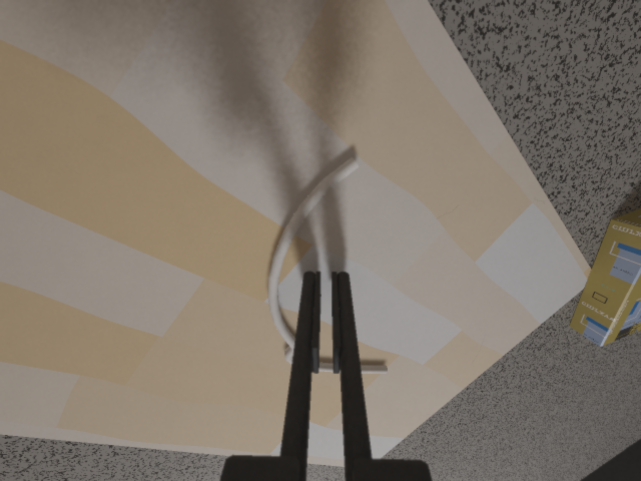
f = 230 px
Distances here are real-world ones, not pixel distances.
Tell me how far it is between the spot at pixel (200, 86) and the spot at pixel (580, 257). A straight line from the spot at pixel (200, 86) to the spot at pixel (580, 257) would be 23.7 cm long.
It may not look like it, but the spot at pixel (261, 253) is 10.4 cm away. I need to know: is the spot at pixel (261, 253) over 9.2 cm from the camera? yes
